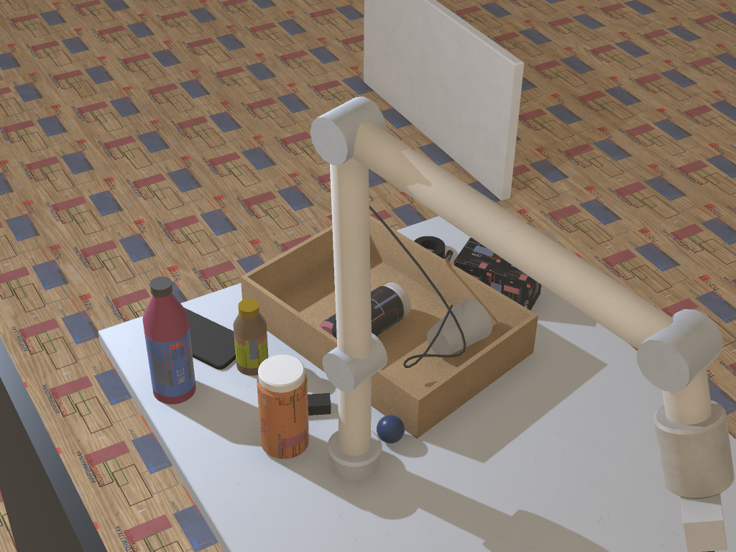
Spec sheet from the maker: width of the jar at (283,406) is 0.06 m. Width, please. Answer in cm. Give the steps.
Actual size = 6.0 cm (given)
So the width is 6.0 cm.
